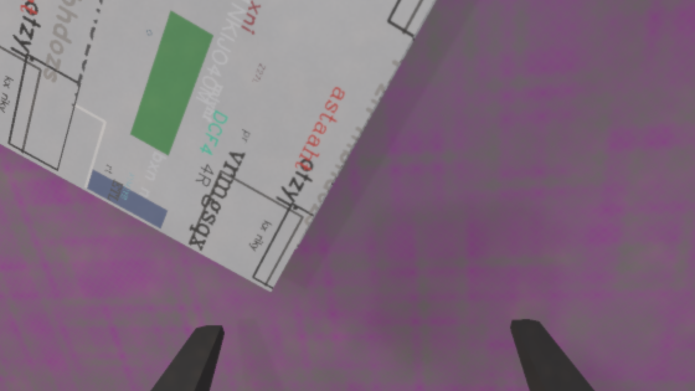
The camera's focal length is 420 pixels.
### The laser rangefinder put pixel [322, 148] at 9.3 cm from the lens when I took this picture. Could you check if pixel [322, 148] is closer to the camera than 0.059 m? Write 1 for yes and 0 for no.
0

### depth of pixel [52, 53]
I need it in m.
0.096

